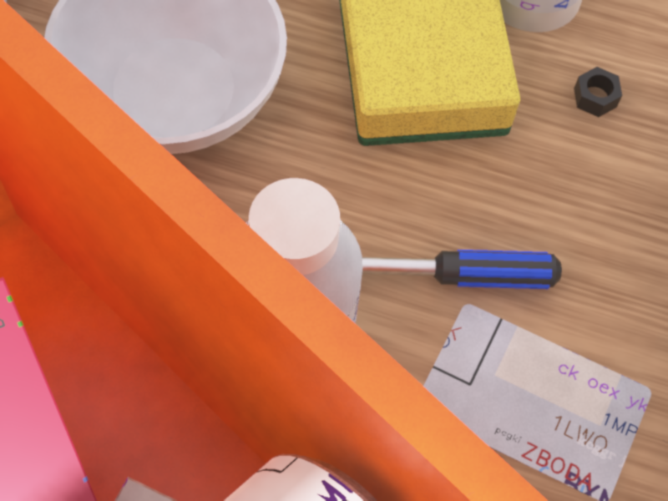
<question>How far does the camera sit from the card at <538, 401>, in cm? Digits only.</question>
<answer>45.8</answer>
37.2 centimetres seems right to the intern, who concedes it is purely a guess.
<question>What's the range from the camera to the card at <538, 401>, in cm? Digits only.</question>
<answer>45.8</answer>
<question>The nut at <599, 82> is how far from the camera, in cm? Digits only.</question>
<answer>52.6</answer>
